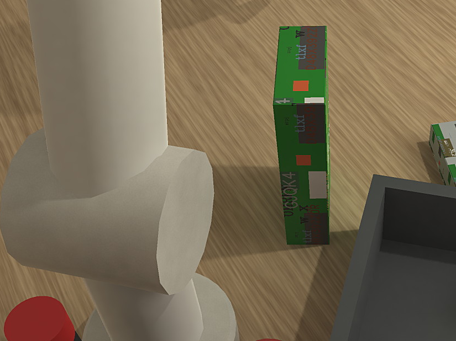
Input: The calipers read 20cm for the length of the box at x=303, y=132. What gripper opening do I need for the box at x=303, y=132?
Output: 4.2cm.
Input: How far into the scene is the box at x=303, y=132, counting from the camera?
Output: 59cm.
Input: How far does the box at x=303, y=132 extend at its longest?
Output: 20cm.
